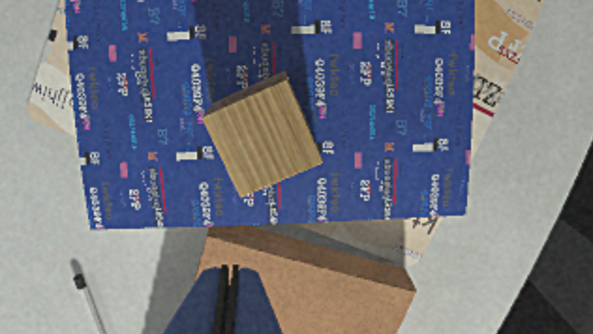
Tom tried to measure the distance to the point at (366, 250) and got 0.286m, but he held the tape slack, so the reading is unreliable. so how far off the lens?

About 0.334m

